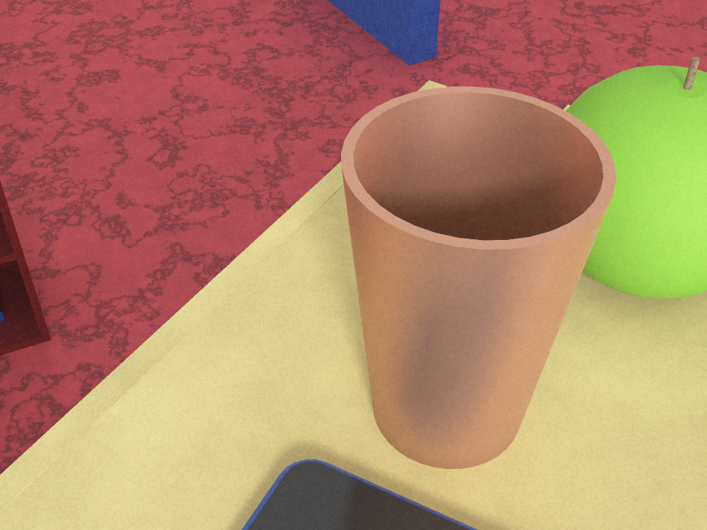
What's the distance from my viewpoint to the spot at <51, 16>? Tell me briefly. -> Close to 2.781 m.
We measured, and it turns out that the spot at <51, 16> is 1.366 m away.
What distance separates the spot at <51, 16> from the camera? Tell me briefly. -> It's 1.366 m.
